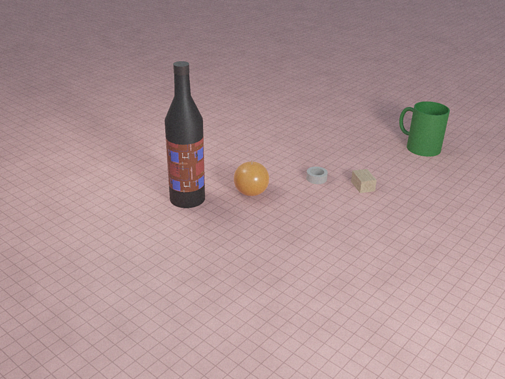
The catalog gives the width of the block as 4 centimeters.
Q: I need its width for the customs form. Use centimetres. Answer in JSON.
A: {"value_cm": 4}
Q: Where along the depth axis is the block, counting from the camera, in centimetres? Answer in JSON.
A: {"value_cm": 92.1}
